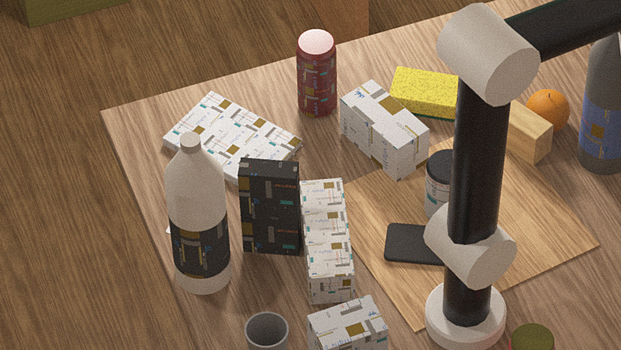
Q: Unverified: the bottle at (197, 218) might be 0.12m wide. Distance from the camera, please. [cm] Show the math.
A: Actual size ~ 8.6 cm
Edge pixels: (168, 215), (226, 210)
Apparent size = sqrt((226 - 168)**2 + (215 - 210)**2) = 58 px
Focal length ~ 1980 px
Distance from the camera = focal length * actual size / apparent size = 1980 * 8.6 / 58 = 293.6 cm
